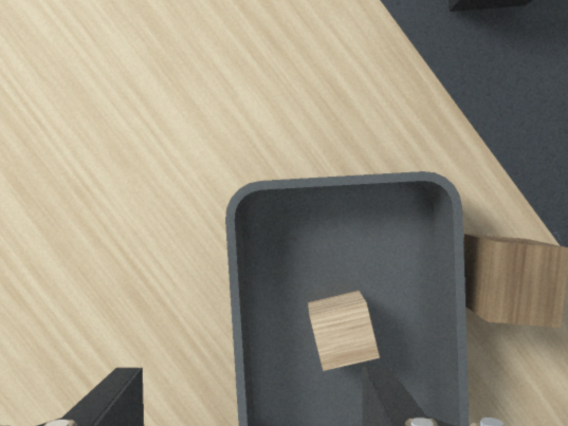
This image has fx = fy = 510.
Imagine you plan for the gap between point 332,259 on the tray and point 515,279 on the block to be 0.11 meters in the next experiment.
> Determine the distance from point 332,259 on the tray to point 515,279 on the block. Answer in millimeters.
92 mm
